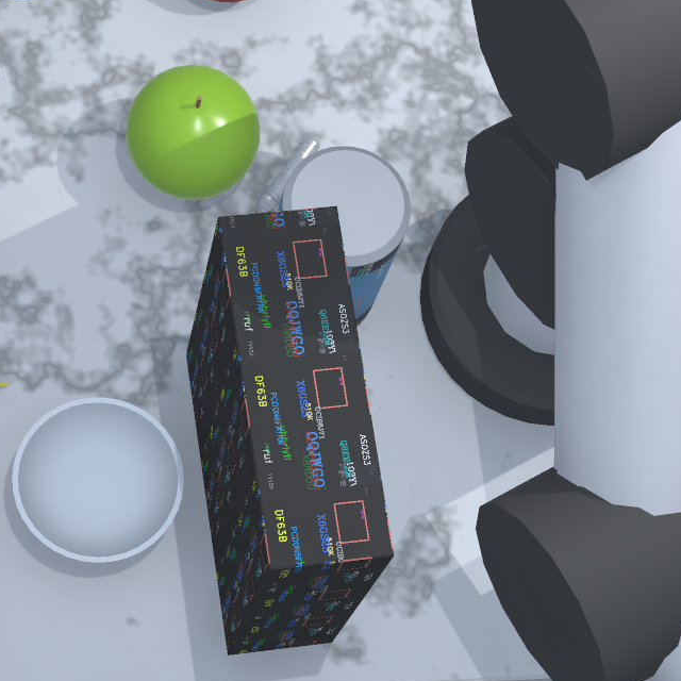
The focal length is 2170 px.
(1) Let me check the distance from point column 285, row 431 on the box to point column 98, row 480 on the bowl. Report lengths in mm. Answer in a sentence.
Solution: The vector from point column 285, row 431 on the box to point column 98, row 480 on the bowl has a length of 215 millimeters.
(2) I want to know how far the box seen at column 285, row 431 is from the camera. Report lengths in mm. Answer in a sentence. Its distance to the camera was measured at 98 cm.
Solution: The depth at the box seen at column 285, row 431 is 980 millimeters.
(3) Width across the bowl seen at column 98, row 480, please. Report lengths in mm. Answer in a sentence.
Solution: The physical width of the bowl seen at column 98, row 480 comes out to 90 millimeters.
